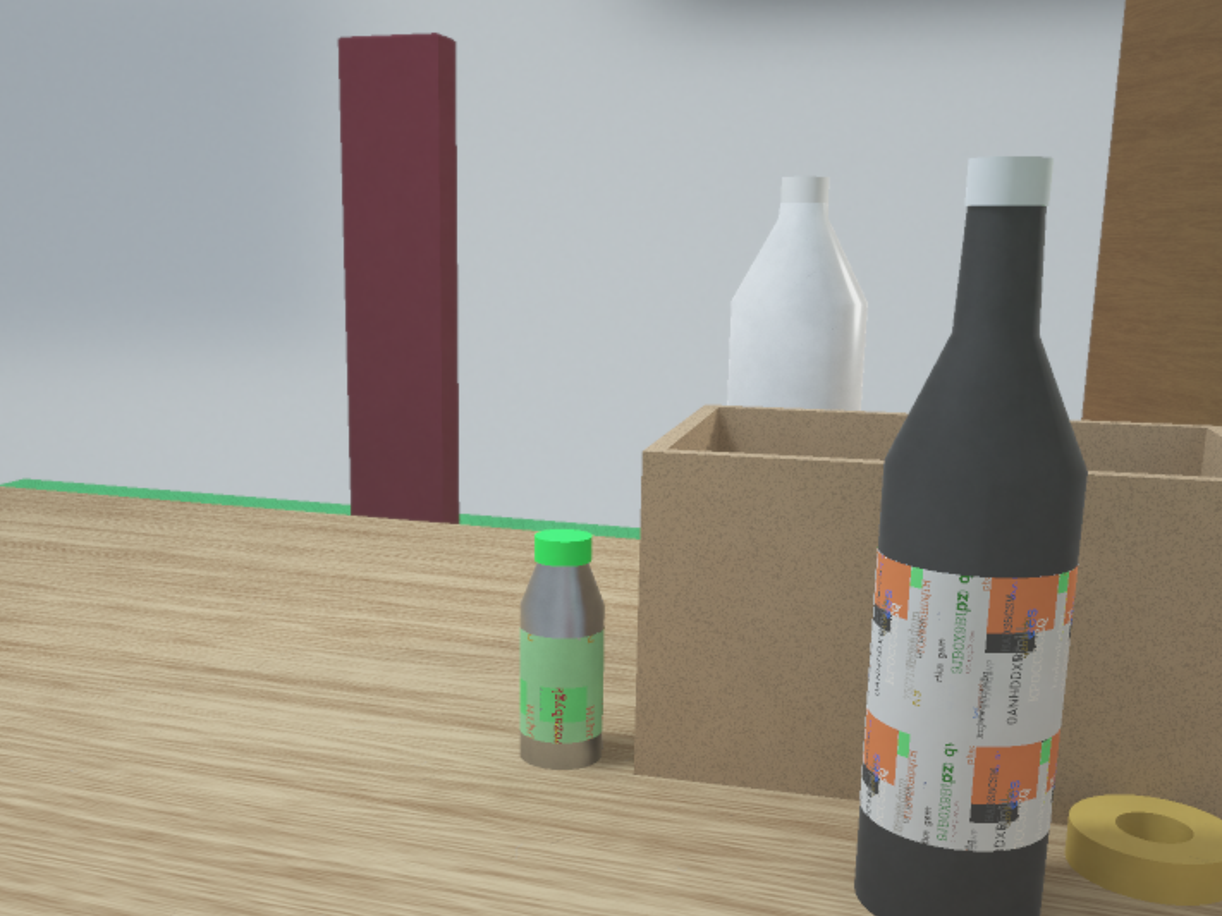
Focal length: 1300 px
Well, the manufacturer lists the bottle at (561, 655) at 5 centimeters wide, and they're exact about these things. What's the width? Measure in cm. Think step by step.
True size ≈ 5.0 cm, as given
There's nothing to calculate: the width is 5.0 cm.
